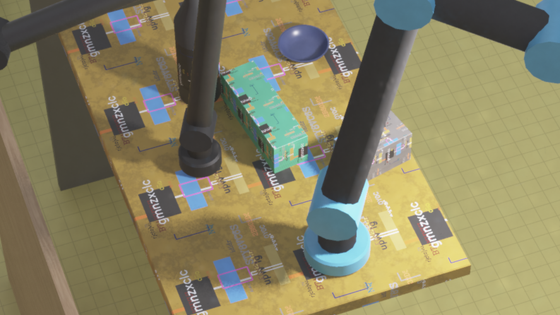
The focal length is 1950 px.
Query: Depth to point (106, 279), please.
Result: 4.19 m.
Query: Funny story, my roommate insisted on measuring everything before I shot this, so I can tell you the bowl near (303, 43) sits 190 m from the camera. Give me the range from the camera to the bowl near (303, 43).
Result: Roughly 3.63 m. The 190 m figure must have the wrong number or unit.
